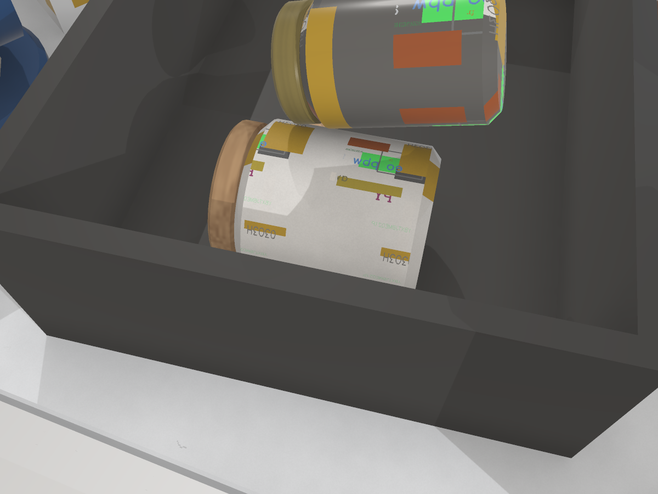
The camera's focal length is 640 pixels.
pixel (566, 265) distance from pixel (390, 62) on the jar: 0.167 m
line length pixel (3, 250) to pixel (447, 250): 0.247 m
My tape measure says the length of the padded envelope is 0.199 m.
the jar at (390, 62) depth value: 0.291 m
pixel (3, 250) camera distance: 0.285 m
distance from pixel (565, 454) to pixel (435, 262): 0.13 m
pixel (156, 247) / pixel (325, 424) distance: 0.143 m
